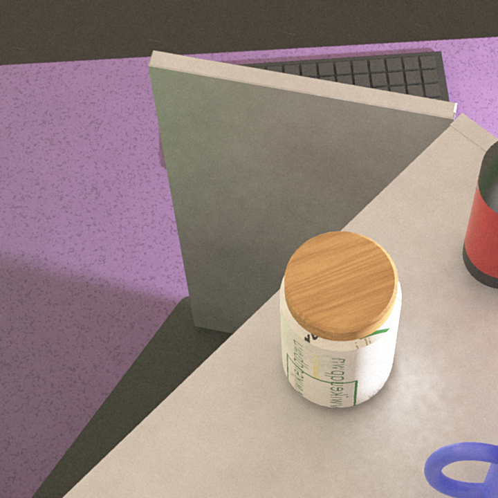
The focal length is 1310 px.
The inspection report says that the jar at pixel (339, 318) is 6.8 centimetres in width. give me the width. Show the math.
True size ~ 6.8 cm (your figure)
No estimate is needed, so the answer is 6.8 cm.
